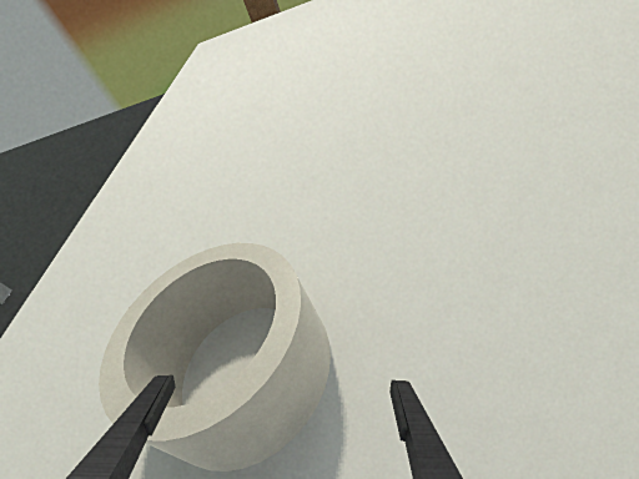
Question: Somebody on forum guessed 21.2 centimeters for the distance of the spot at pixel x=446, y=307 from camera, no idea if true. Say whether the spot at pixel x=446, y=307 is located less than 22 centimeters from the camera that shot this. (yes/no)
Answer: Yes.

